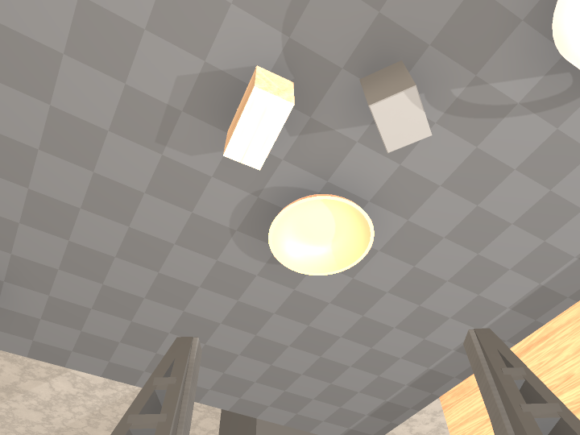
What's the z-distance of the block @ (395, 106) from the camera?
28.1 centimetres.
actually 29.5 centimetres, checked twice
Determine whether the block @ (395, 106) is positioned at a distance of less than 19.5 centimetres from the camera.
No.
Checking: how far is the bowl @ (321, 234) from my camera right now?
41.8 centimetres.
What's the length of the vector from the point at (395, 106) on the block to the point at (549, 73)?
12.9 centimetres.
